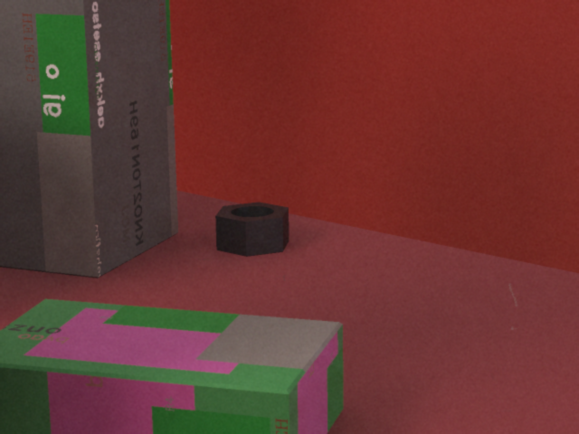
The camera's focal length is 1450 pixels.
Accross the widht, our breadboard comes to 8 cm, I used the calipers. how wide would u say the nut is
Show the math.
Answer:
Depth ≈ 54.6 cm
Endpoints: (216, 230), (288, 227)
Size in the image = √((288 − 216)² + (230 − 227)²) = 72 px
Physical size = depth × size in the image ÷ focal length = 54.6 × 72 ÷ 1450 = 2.7 cm
